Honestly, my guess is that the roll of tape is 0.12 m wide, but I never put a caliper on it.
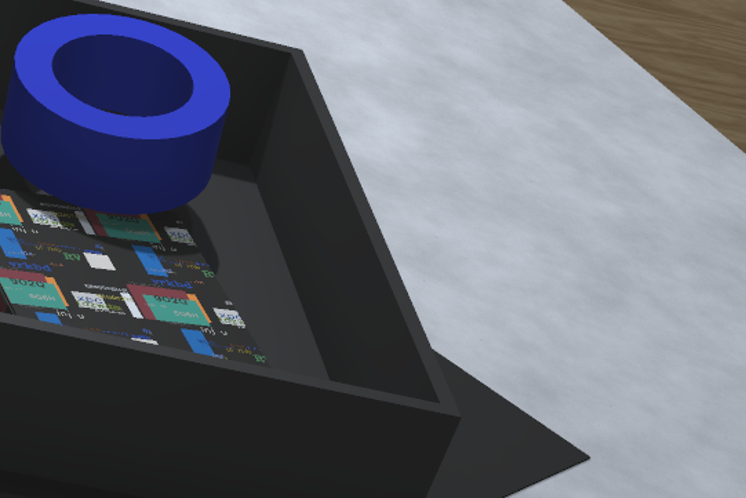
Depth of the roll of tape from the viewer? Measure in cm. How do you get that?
True size: about 11.3 cm
Edge pixels: (8, 89), (220, 139)
Apparent size = sqrt((220 - 8)^2 + (139 - 89)^2) = 218 px
Focal length: about 3040 px
Distance = focal length * true size / apparent size = 3040 * 11.3 / 218 = 157.6 cm
